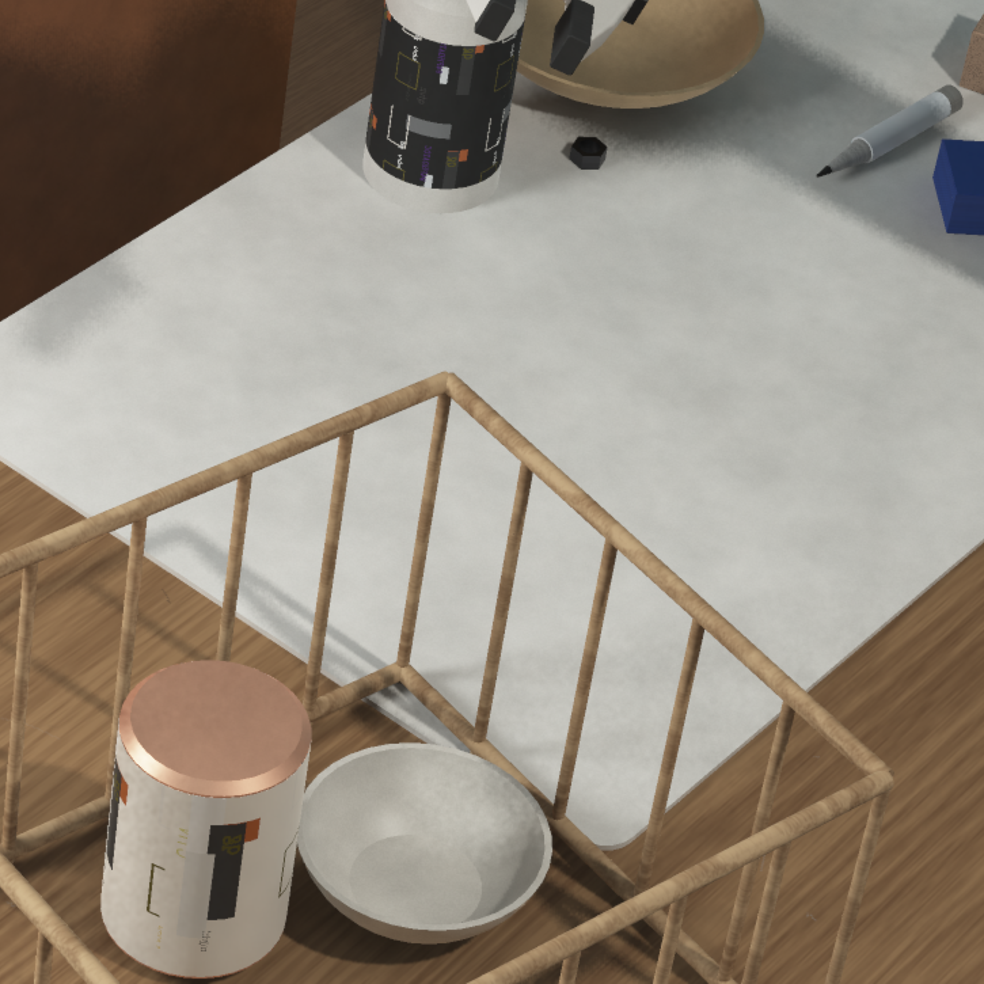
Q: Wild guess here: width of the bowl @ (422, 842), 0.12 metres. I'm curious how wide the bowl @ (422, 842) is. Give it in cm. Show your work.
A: Distance from the camera ≈ 172.1 cm
Endpoints: (300, 826), (549, 861)
Apparent span = √((549 − 300)² + (861 − 826)²) = 251 px
Focal length ≈ 4270 px
Real span = distance from the camera × apparent span ÷ focal length = 172.1 × 251 ÷ 4270 = 10.1 cm
